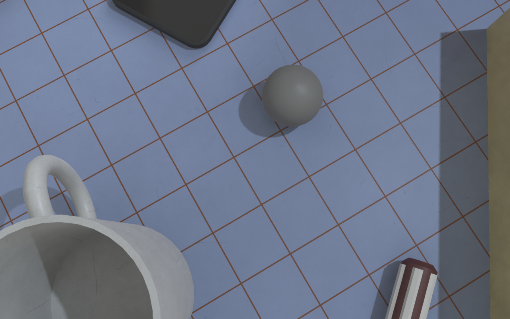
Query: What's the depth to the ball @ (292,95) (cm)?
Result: ~24.7 cm
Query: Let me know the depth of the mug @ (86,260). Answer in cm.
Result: ~26.2 cm
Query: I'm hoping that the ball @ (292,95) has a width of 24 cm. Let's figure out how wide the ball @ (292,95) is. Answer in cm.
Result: ~3.6 cm
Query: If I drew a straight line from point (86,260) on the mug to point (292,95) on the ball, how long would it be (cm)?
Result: ~15.9 cm
